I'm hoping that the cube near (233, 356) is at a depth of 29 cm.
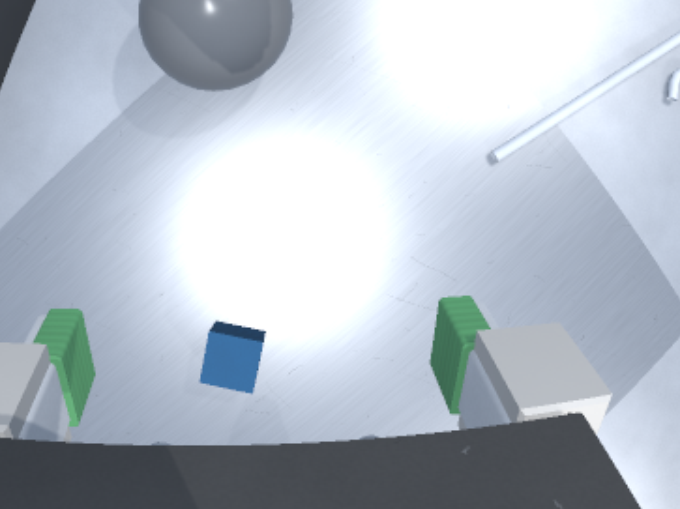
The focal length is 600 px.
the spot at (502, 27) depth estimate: 26.8 cm
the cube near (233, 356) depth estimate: 24.7 cm
